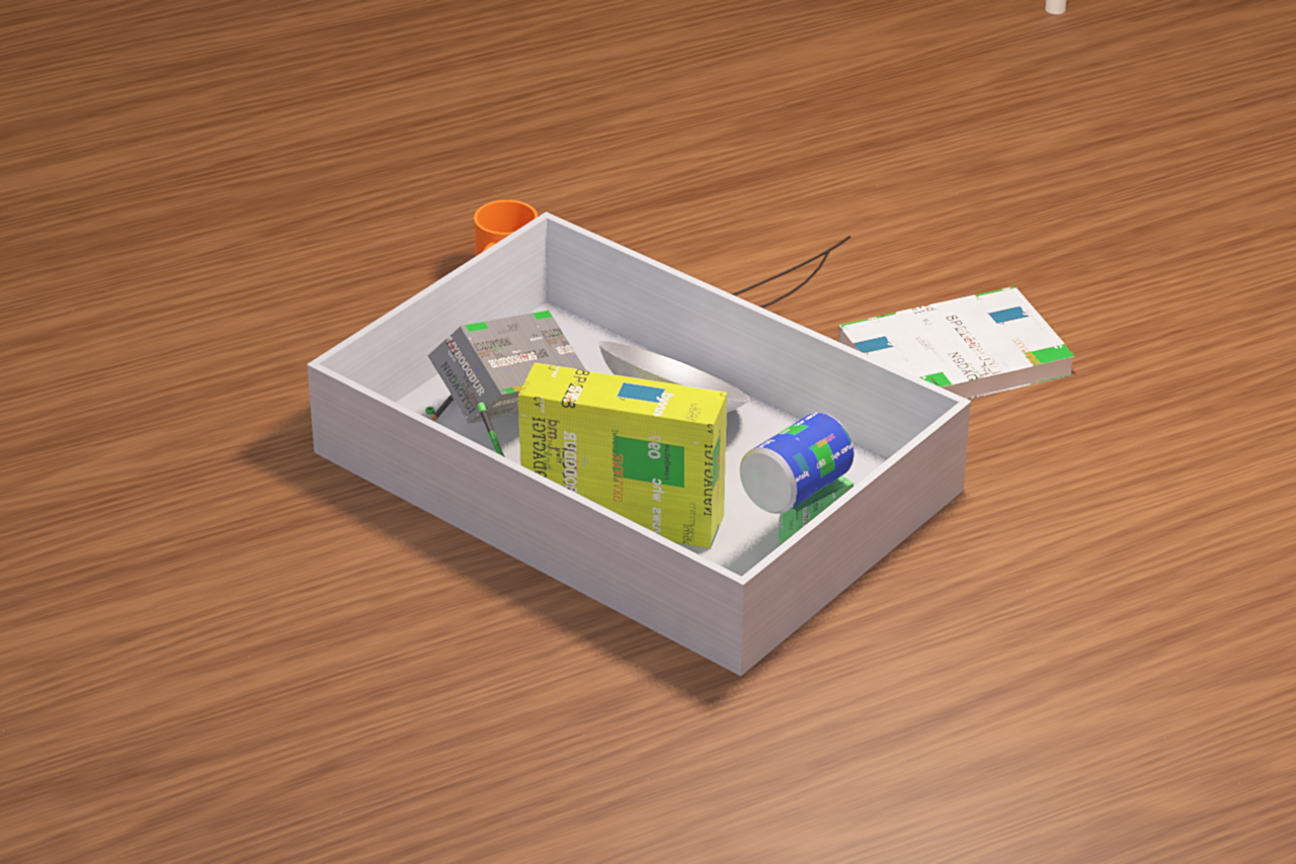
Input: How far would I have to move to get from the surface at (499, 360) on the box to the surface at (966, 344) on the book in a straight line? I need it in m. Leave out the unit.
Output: 0.56
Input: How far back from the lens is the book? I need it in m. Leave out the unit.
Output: 3.52
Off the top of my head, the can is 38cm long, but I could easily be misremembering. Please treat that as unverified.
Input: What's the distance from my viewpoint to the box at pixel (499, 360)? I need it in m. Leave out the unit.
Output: 3.32
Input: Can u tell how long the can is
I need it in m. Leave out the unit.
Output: 0.13
